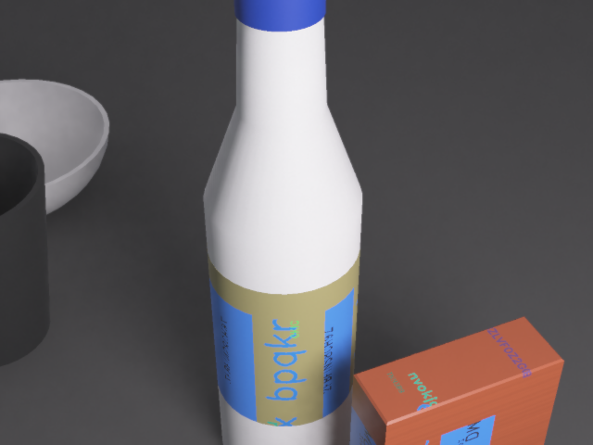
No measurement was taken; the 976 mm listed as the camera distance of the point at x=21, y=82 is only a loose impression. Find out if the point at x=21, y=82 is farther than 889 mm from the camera nope
